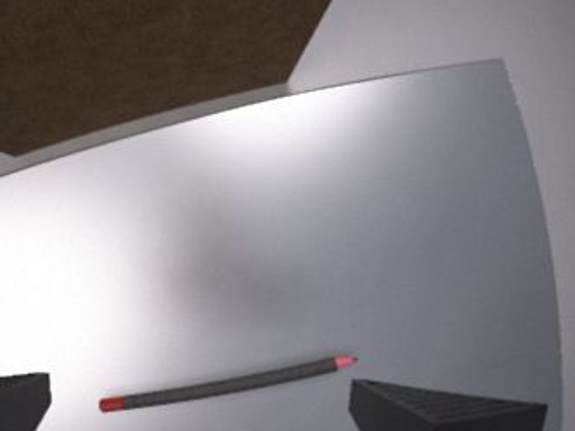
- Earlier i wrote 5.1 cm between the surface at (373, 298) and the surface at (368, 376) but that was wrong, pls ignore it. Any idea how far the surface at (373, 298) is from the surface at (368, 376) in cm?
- From the surface at (373, 298) to the surface at (368, 376) it is 4.5 cm.
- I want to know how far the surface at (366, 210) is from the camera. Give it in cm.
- In camera coordinates, the surface at (366, 210) has a depth of 25 cm.
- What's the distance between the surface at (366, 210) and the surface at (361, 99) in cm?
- The direct distance between the surface at (366, 210) and the surface at (361, 99) works out to 6.3 cm.
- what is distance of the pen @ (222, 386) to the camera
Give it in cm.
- In camera coordinates, the pen @ (222, 386) has a depth of 22.5 cm.
